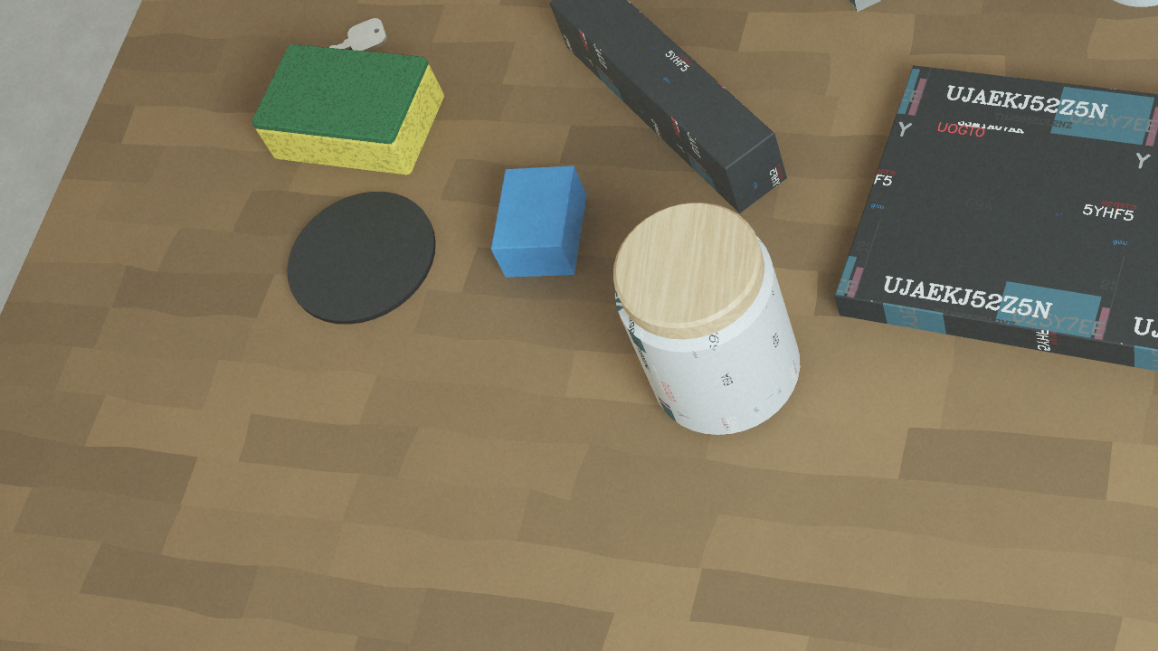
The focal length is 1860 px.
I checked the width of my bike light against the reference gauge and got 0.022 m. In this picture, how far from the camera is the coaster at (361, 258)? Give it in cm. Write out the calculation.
True size ~ 9.7 cm
Endpoints: (295, 297), (427, 218)
Size in the image = sqrt((427 - 295)**2 + (297 - 218)**2) = 154 px
Depth = focal length * true size / size in the image = 1860 * 9.7 / 154 = 117.2 cm
